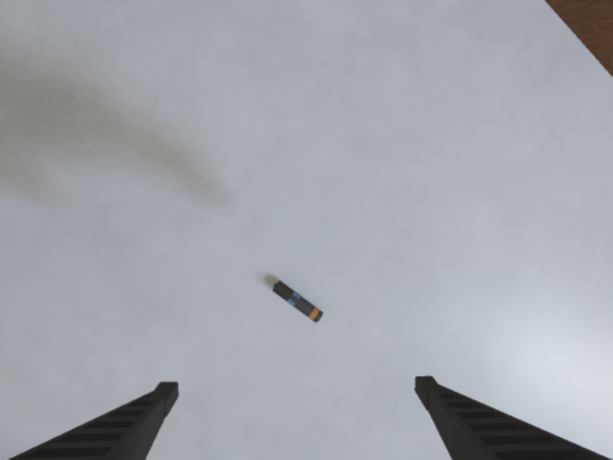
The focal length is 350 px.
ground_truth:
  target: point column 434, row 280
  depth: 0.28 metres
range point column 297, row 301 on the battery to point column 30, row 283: 0.21 metres
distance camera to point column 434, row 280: 0.28 metres
